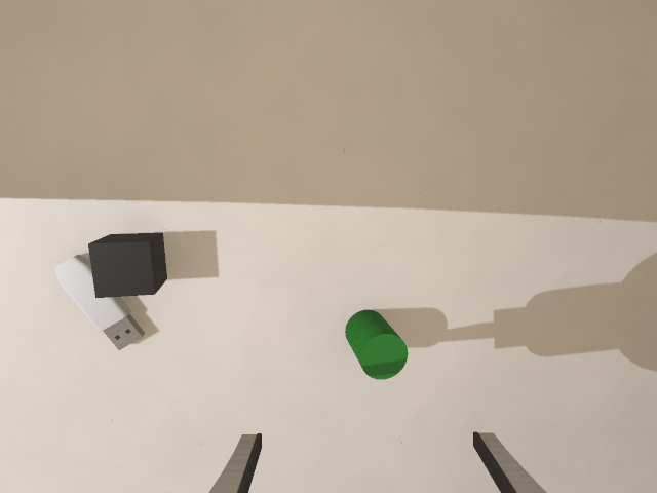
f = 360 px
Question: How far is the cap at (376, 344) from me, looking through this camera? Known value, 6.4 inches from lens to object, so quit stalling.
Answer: Depth: 6.4 inches.

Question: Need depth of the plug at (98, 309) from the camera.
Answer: It's 6.2 inches away.

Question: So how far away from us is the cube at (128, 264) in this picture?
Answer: That's 5.6 inches.

